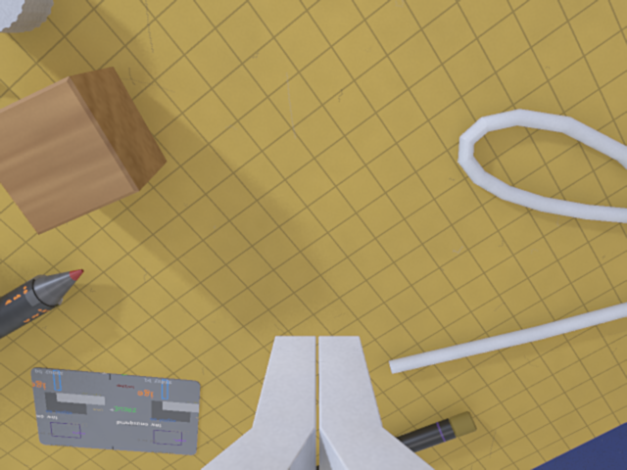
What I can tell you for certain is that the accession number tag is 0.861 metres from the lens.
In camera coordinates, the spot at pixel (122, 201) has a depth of 0.206 metres.
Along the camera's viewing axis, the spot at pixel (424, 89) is 0.191 metres out.
